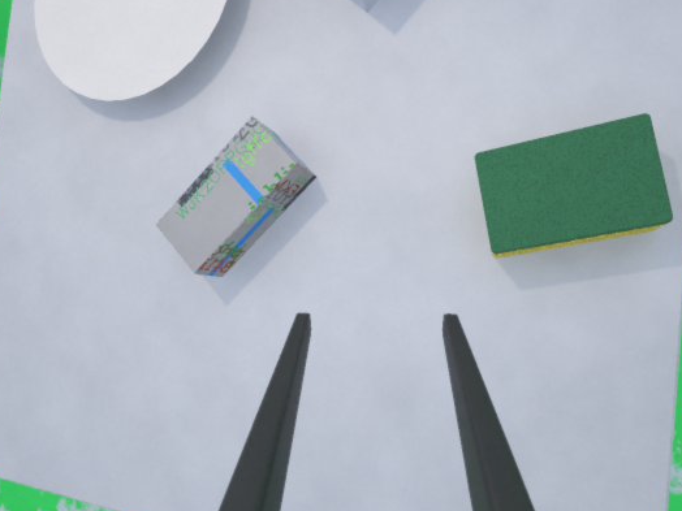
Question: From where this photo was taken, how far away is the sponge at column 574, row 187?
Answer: Approximately 27.3 cm.

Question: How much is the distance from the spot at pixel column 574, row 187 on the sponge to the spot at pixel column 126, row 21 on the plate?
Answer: Approximately 38.7 cm.

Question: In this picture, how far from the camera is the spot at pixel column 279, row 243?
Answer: Approximately 36.7 cm.

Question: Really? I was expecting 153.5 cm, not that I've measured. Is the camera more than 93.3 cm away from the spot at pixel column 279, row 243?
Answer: No.

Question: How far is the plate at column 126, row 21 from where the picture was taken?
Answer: Approximately 43 cm.

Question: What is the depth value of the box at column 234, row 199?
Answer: Approximately 34.1 cm.

